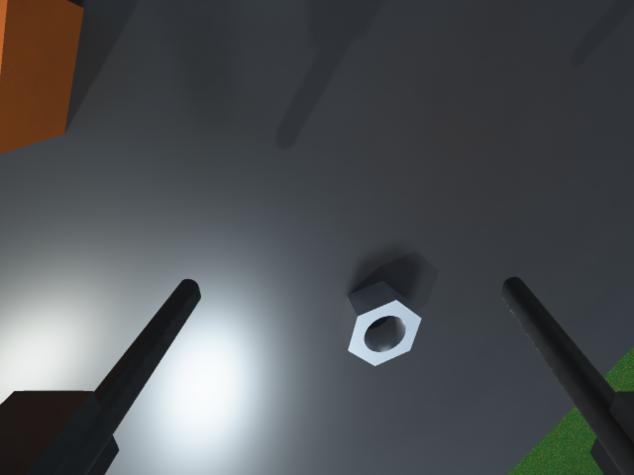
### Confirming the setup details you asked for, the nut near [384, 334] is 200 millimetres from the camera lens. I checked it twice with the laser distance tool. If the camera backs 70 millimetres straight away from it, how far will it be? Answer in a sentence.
That comes to 270 millimetres.

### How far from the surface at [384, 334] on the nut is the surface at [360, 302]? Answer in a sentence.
The straight-line distance between the surface at [384, 334] on the nut and the surface at [360, 302] is 32 millimetres.

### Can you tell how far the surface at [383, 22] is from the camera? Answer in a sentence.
Along the camera's viewing axis, the surface at [383, 22] is 142 millimetres out.

